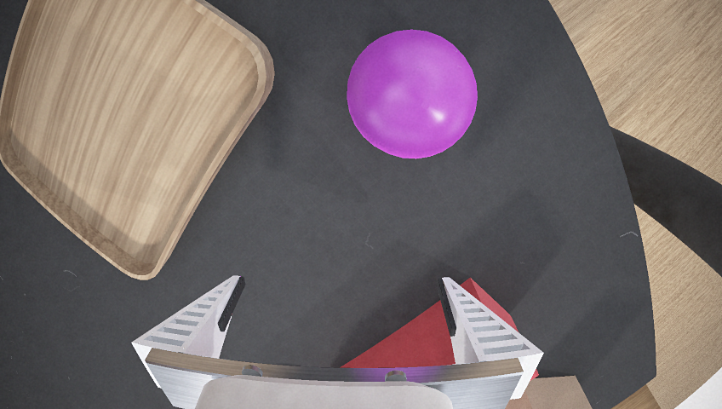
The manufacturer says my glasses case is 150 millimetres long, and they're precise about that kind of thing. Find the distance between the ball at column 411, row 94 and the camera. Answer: Looks like 87 millimetres.
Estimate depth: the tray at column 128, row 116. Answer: About 123 millimetres from the camera.
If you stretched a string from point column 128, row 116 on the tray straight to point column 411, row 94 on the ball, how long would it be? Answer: Straight line: 122 millimetres.
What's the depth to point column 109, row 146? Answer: Somewhere near 128 millimetres.
